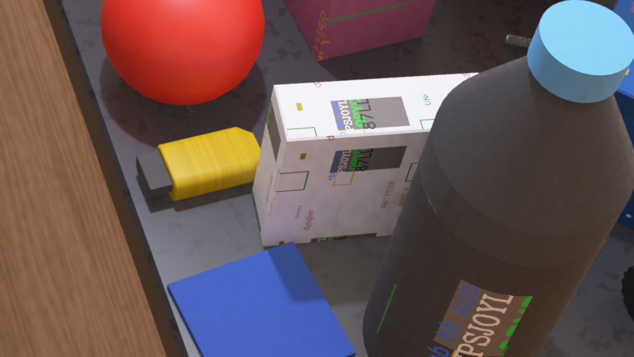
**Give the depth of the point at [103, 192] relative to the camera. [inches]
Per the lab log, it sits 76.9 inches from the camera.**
76.9

